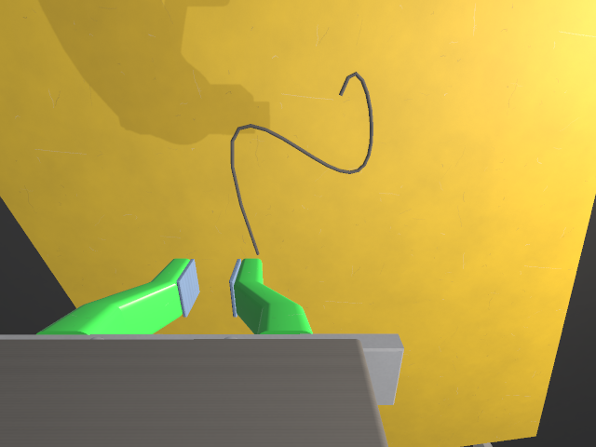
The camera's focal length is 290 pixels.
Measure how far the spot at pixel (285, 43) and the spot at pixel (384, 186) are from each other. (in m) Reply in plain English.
About 0.2 metres apart.
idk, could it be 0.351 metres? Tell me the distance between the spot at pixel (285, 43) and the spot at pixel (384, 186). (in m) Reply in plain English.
roughly 0.2 metres
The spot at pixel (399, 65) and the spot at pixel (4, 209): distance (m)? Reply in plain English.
The distance is about 1.775 metres.
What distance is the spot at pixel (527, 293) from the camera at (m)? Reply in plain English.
Its depth is about 0.456 metres.
